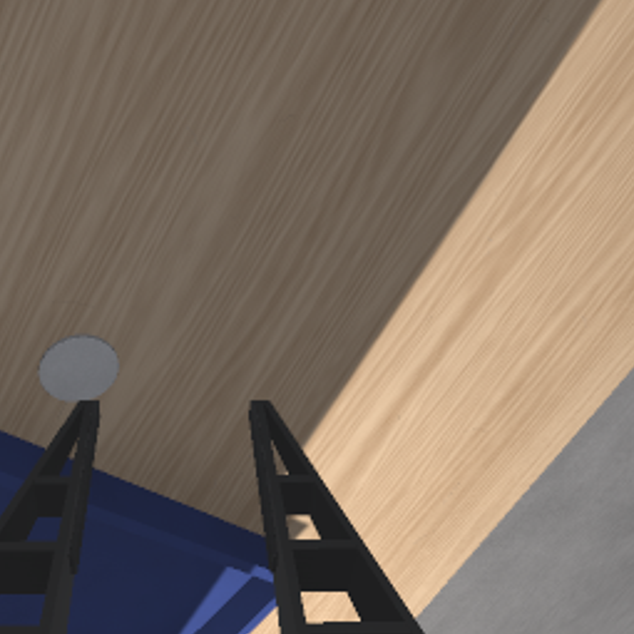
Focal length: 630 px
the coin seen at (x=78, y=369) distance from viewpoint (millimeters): 176
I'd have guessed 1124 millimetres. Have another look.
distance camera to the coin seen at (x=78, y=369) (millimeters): 176
